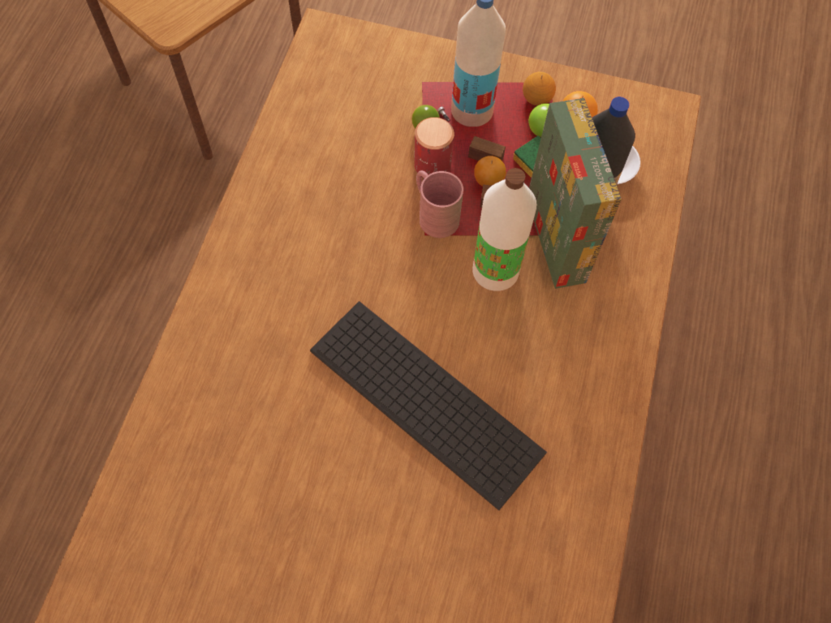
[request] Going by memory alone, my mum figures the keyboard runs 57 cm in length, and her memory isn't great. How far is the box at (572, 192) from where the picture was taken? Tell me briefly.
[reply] Looks like 141 cm.
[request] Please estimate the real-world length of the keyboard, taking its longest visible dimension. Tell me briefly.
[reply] Roughly 43 cm.
